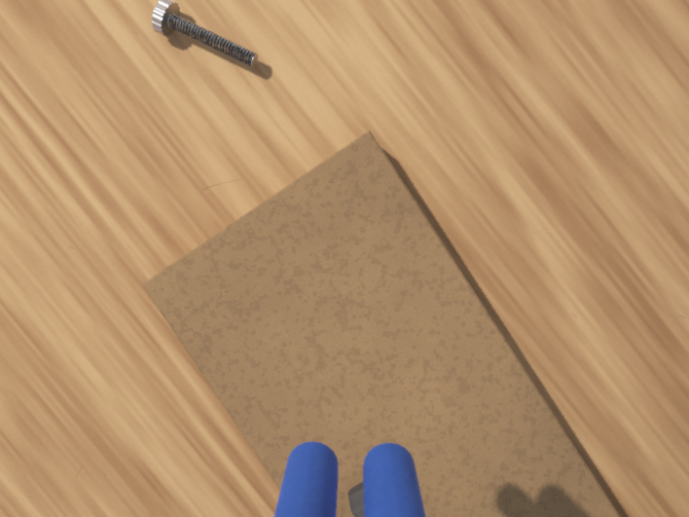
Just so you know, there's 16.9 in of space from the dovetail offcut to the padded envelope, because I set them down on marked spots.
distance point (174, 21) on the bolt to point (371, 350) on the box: 6.2 in
